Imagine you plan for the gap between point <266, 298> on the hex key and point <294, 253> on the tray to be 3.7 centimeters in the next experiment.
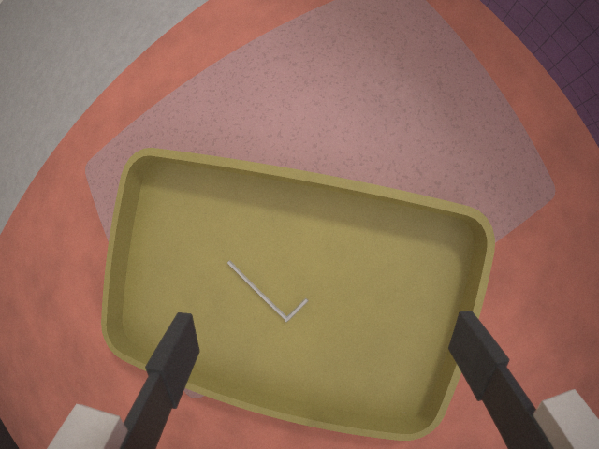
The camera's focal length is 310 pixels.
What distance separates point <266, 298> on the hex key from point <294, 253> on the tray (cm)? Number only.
4.4
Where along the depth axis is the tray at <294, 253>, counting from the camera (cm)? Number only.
24.5
